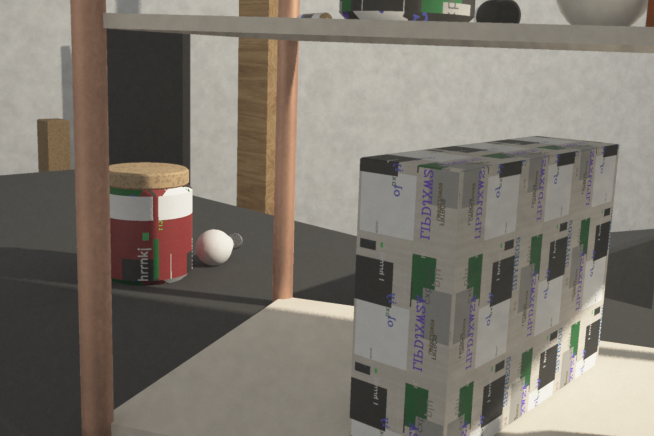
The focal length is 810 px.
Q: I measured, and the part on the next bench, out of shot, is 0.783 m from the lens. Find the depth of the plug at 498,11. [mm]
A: roughly 506 millimeters
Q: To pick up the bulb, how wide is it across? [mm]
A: roughly 36 millimeters
